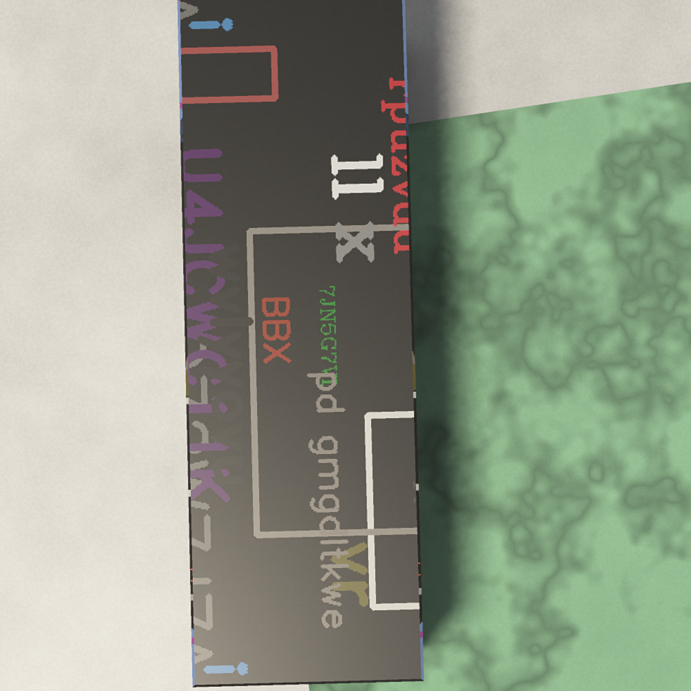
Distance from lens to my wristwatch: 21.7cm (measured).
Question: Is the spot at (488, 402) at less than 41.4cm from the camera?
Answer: no

